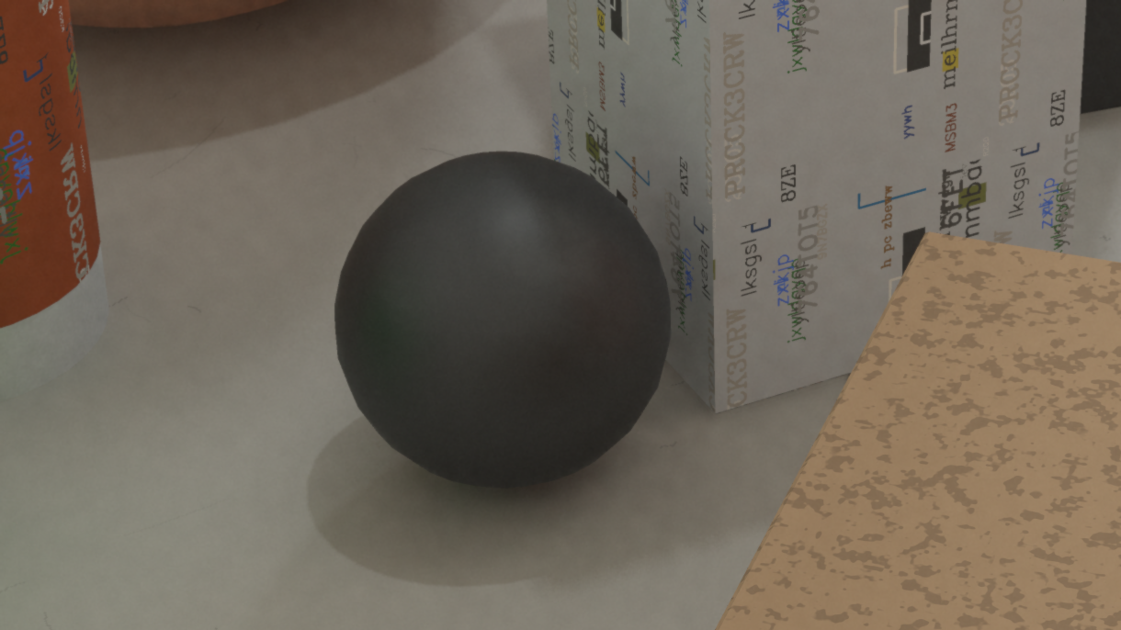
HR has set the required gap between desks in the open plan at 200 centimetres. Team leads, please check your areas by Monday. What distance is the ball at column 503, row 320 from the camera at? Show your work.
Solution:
True size ≈ 5.6 cm
Edge pixels: (334, 319), (670, 319)
Size in the image = 670 − 334 = 336 px
Focal length ≈ 3350 px
Distance = focal length × true size / size in the image = 3350 × 5.6 / 336 = 55.8 cm
